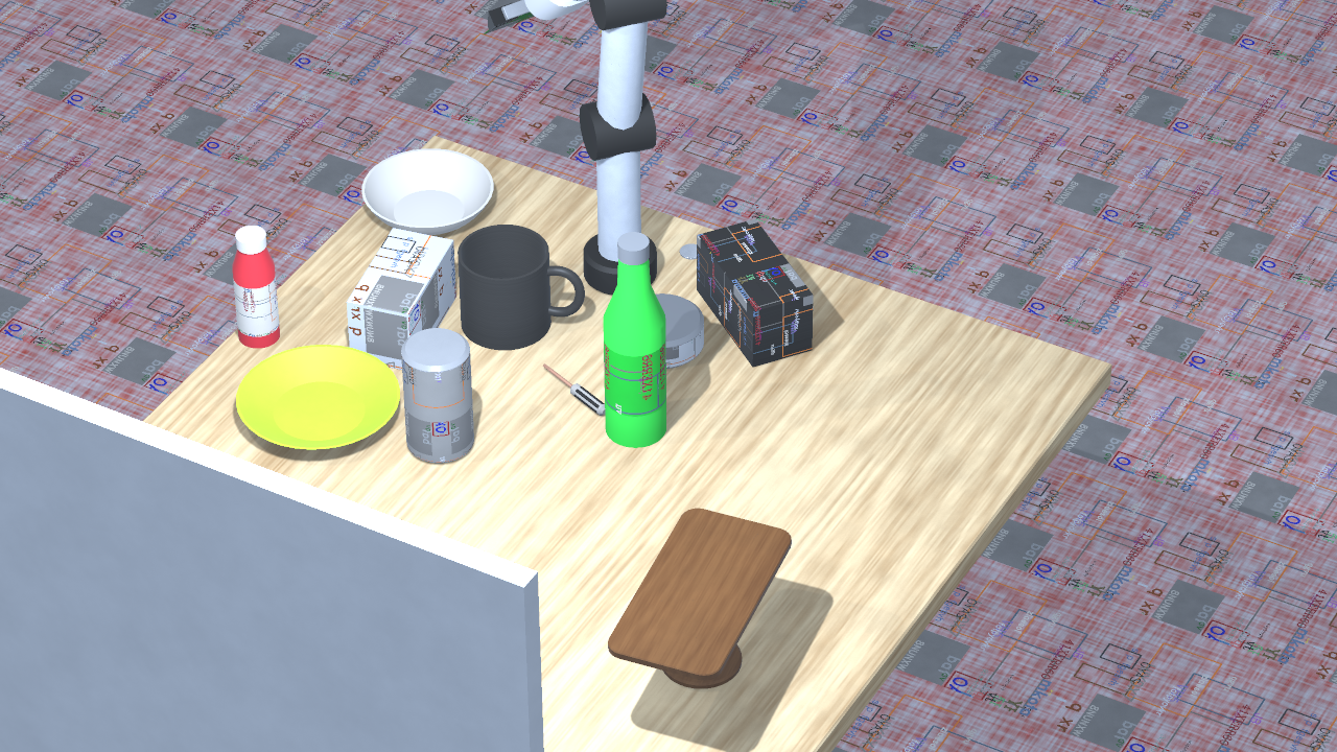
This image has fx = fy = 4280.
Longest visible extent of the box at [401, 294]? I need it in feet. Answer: 0.5 ft
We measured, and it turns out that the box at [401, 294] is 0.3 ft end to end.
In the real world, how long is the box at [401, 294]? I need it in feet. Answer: 0.3 ft
